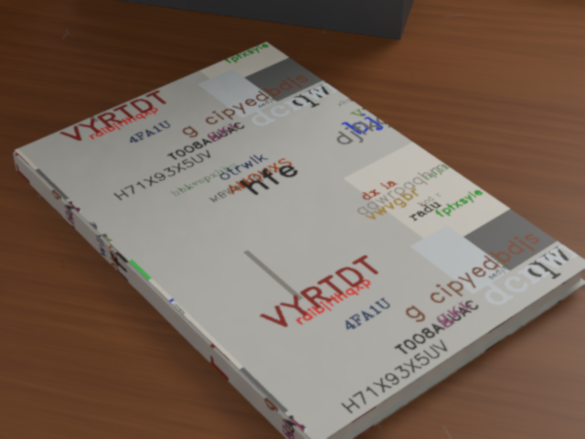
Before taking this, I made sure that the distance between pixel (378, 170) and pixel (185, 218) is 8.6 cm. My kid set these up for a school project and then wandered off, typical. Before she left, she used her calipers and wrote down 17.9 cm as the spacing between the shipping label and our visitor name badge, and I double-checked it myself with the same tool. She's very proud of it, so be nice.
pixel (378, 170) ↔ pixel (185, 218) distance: 8.6 cm
